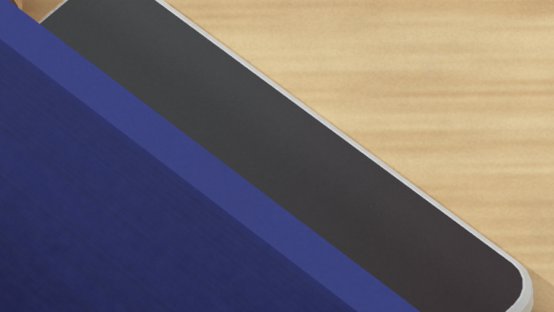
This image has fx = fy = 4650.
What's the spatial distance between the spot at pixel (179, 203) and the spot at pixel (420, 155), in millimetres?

Approx. 206 millimetres

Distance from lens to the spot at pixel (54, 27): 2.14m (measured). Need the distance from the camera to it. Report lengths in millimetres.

2140 millimetres

